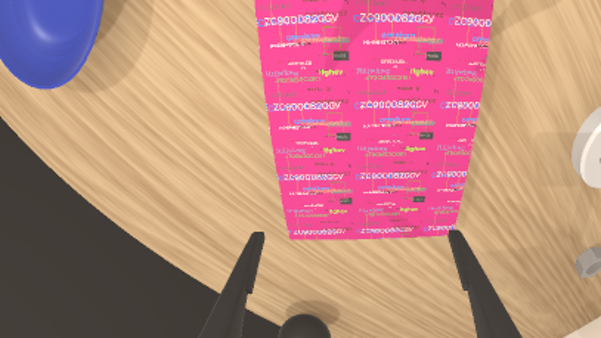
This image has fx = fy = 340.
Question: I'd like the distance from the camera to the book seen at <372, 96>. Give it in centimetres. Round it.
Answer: 21

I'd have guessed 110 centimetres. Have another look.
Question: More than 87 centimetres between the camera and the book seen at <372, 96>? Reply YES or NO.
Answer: NO

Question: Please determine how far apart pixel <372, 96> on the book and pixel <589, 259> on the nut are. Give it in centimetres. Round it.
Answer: 36

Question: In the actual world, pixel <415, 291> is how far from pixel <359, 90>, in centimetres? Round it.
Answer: 27

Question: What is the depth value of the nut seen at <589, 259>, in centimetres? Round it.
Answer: 30

